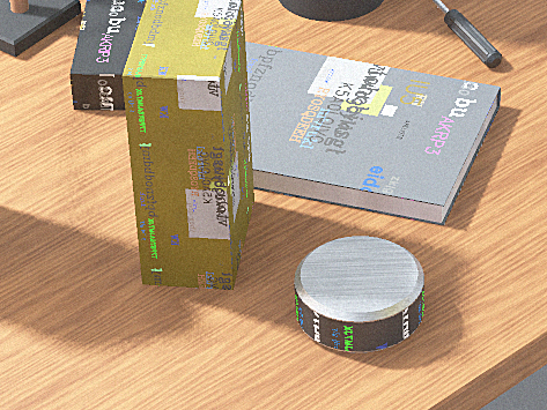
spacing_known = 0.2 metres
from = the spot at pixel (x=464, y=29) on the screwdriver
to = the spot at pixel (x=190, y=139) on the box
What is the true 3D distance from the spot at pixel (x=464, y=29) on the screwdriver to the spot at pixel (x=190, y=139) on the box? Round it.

0.2 metres.

